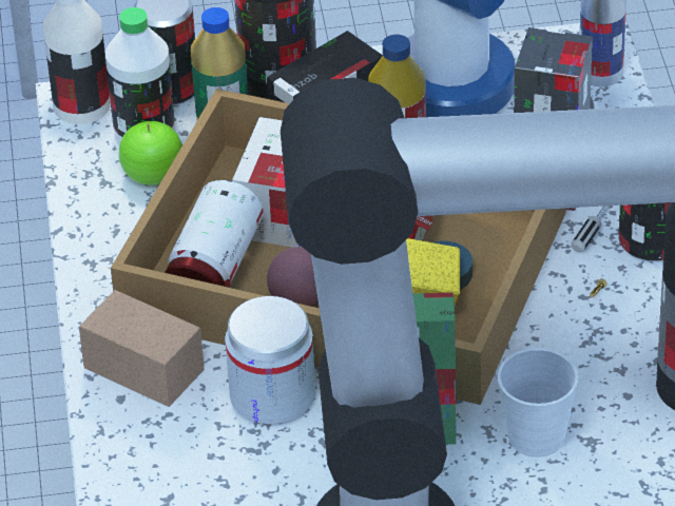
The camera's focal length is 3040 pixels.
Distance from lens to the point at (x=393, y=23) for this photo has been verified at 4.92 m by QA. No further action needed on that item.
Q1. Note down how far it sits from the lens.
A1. 4.92 m

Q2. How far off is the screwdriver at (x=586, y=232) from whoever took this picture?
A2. 3.22 m

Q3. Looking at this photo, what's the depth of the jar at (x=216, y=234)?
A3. 3.13 m

